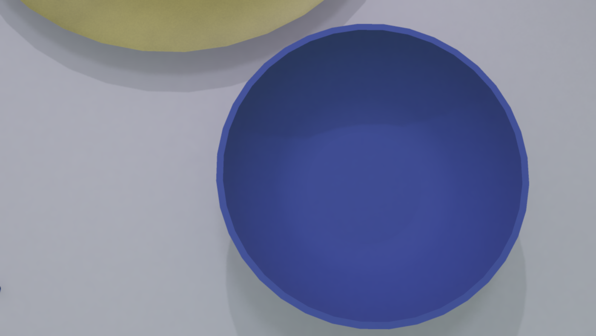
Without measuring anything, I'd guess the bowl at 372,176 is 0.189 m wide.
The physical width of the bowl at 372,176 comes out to 0.137 m.
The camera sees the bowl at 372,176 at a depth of 0.361 m.
